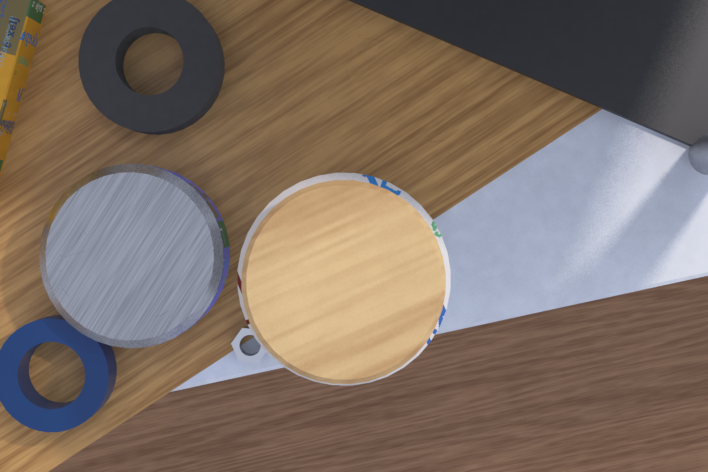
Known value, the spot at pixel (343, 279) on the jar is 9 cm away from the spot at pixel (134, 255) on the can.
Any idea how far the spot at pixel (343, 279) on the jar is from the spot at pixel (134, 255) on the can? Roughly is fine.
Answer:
9 cm
